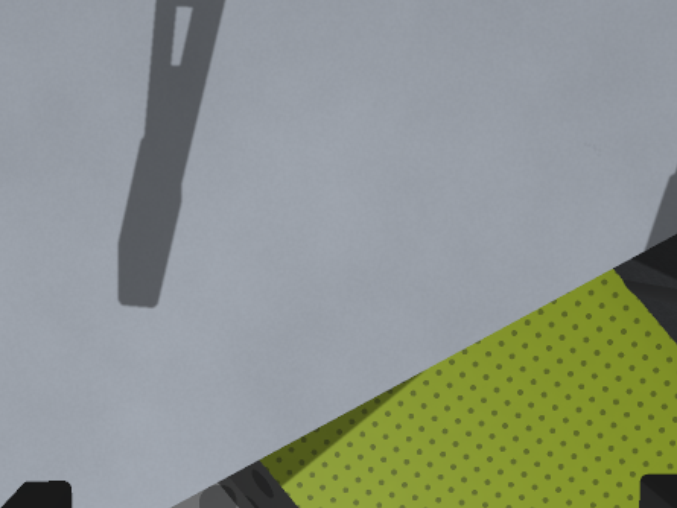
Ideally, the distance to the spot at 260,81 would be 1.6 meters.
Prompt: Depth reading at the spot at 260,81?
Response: approximately 0.146 meters

